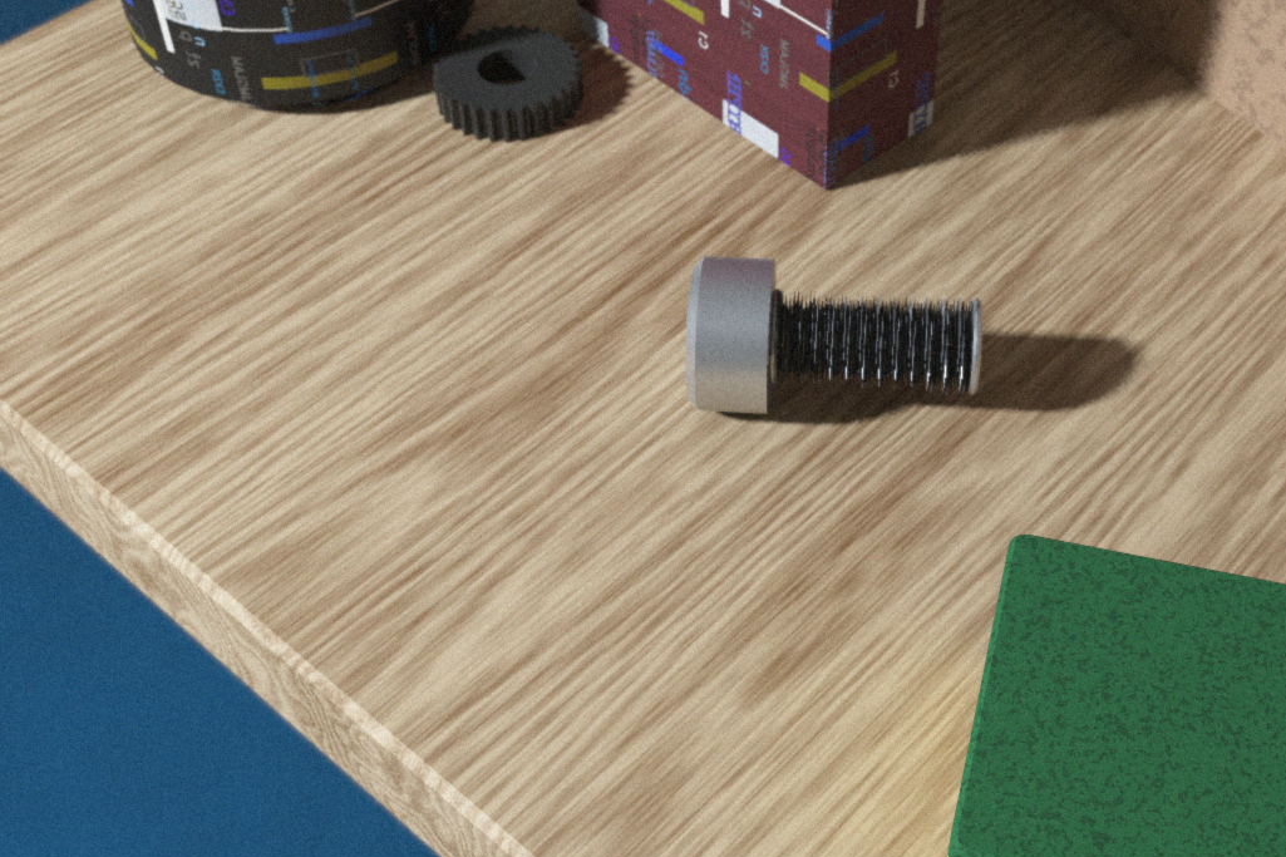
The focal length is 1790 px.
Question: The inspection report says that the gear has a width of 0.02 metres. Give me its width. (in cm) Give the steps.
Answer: True size = 2.0 cm (from the question)
So the width is 2.0 cm.
